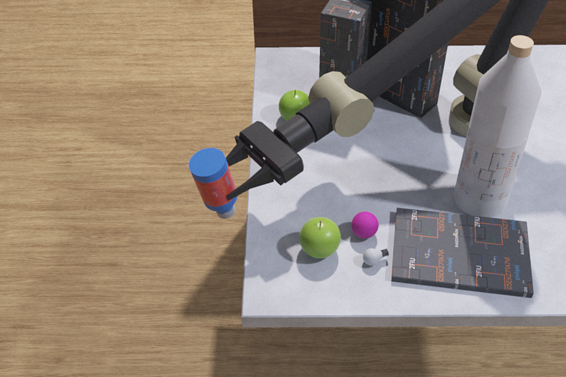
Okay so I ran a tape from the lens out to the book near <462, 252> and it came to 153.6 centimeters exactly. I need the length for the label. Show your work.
Depth ≈ 153.6 cm (as stated)
Edge pixels: (393, 245), (530, 259)
Size in the image = sqrt((530 - 393)^2 + (259 - 245)^2) = 138 px
Focal length ≈ 730 px
Physical size = depth * size in the image / focal length = 153.6 * 138 / 730 = 29.0 cm
